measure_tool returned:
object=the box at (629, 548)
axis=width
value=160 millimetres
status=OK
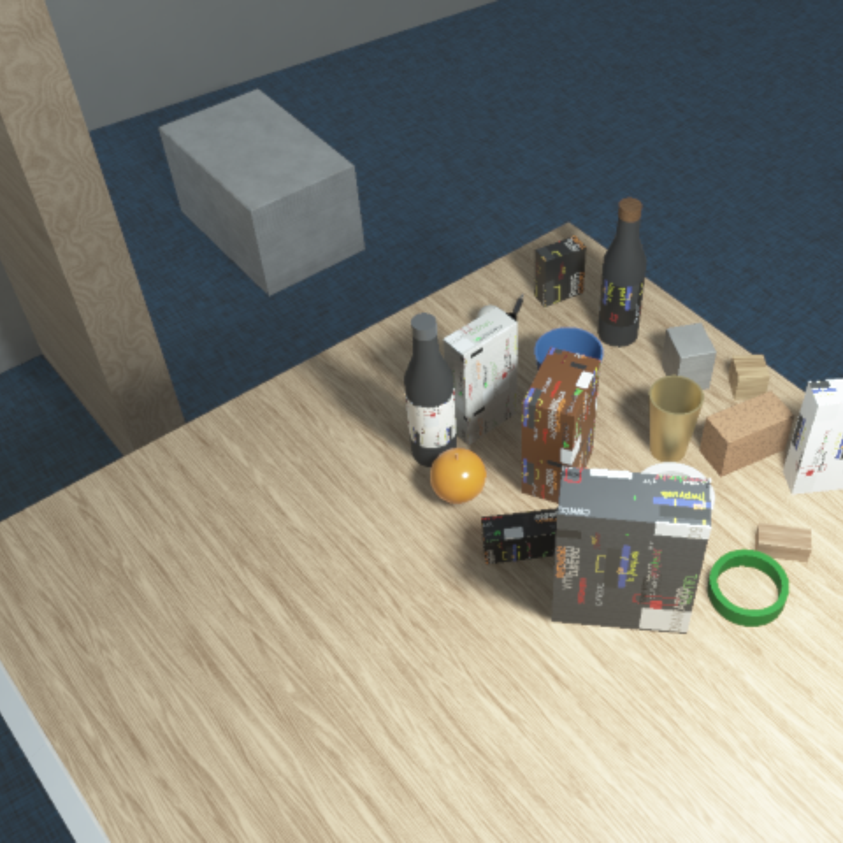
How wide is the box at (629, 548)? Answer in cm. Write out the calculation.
Real span = 16.0 cm (given)
So the width is 16.0 cm.
